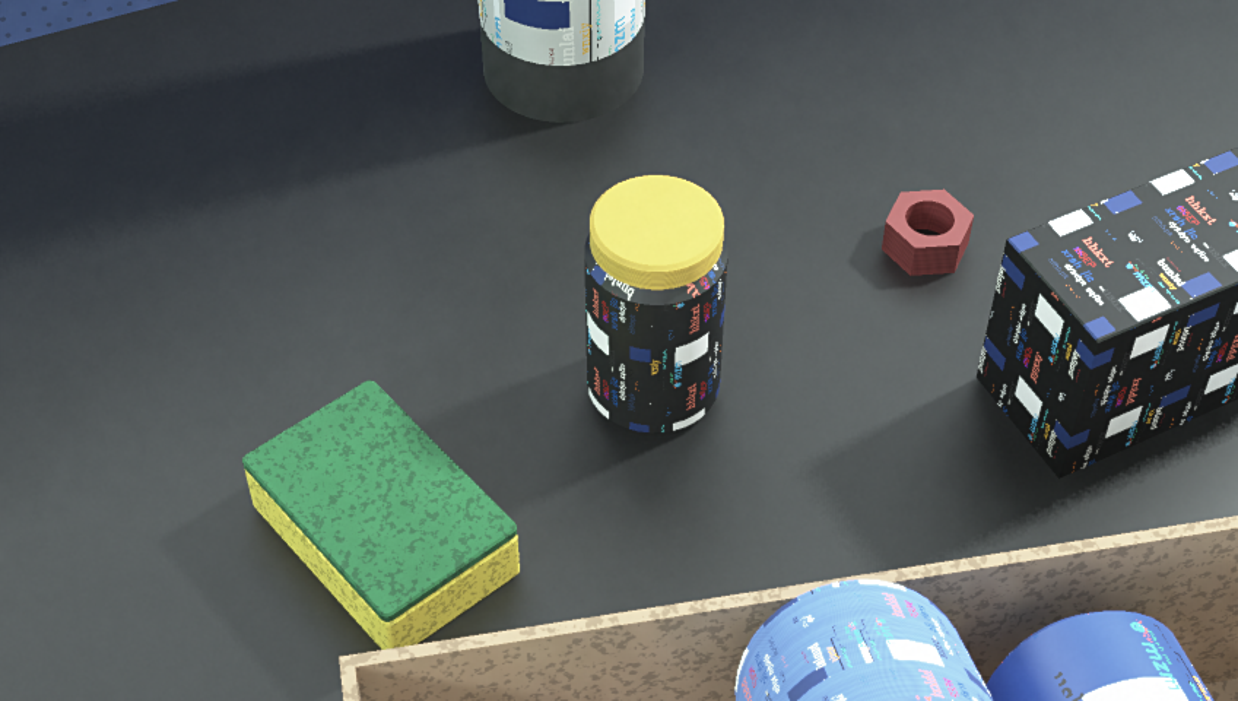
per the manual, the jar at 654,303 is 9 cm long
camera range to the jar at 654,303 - 61.1 cm
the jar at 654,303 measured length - 9 cm
